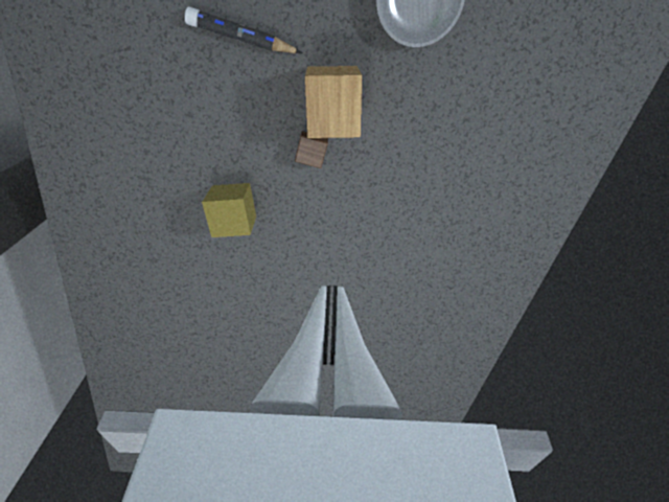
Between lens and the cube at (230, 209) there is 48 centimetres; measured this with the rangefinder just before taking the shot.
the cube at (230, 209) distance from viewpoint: 48 centimetres
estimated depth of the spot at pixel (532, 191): 53.1 centimetres
